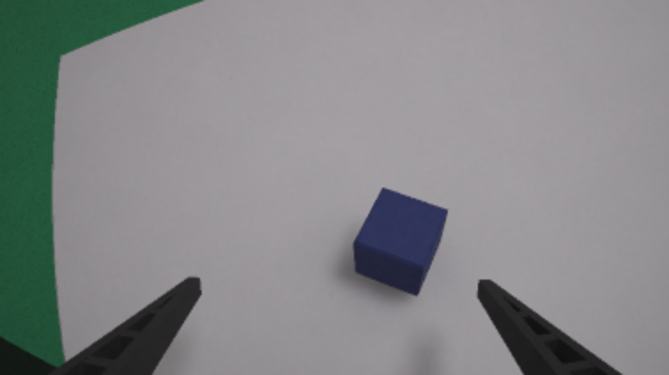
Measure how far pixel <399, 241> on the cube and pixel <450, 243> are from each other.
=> 3.9 cm
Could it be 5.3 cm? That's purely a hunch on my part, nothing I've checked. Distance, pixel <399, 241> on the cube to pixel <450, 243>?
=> 3.9 cm
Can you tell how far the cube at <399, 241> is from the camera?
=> 16.1 cm
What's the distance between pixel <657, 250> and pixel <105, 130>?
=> 30.4 cm
